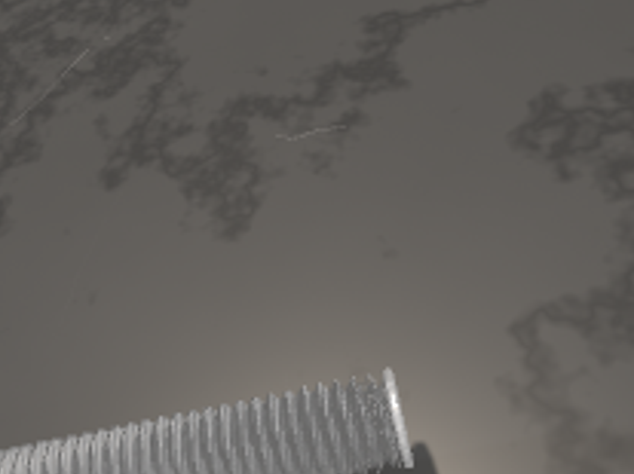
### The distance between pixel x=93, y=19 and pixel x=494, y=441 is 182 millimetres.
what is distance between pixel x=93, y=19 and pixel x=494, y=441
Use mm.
182 millimetres

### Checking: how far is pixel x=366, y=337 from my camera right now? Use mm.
162 millimetres

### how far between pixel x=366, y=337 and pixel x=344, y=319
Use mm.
7 millimetres

